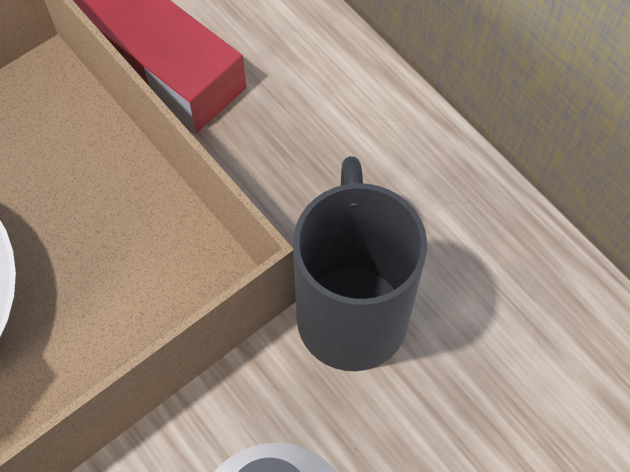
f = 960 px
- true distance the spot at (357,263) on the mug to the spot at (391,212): 8cm.
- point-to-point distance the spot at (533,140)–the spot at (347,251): 39.2cm.
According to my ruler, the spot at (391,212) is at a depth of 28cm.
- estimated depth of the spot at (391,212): 28cm.
